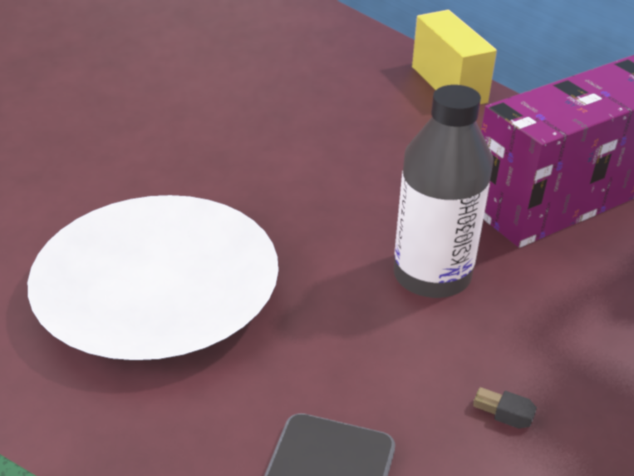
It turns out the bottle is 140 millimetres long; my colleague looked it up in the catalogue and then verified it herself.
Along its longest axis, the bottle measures 140 millimetres.
